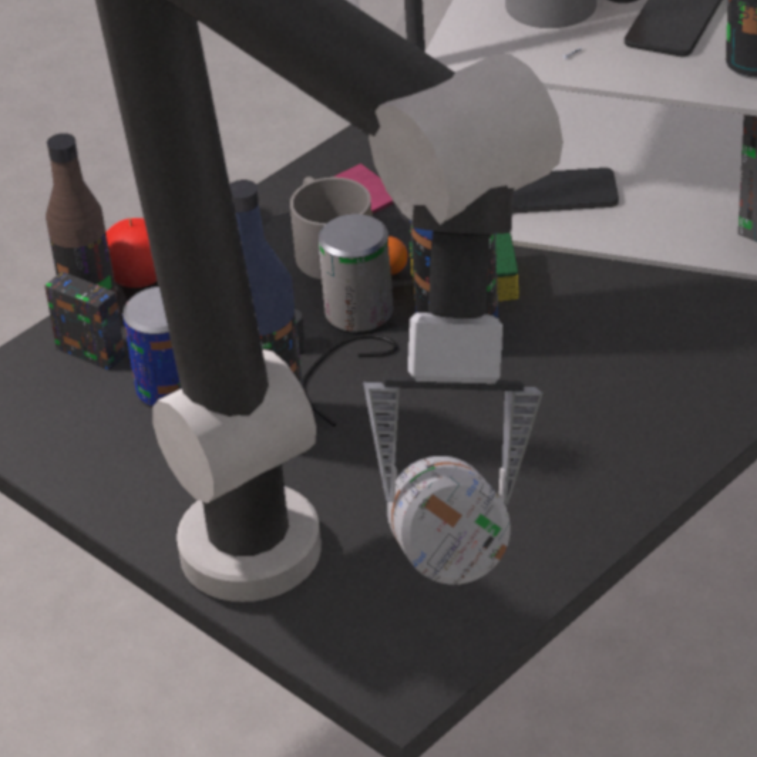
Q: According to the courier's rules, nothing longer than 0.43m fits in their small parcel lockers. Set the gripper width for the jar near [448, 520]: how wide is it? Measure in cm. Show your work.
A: Distance from the camera ≈ 180.0 cm
Edge pixels: (402, 549), (492, 489)
Span in the image = √((492 − 402)² + (549 − 489)²) = 108 px
Focal length ≈ 2330 px
Actual span = distance from the camera × span in the image ÷ focal length = 180.0 × 108 ÷ 2330 = 8.3 cm
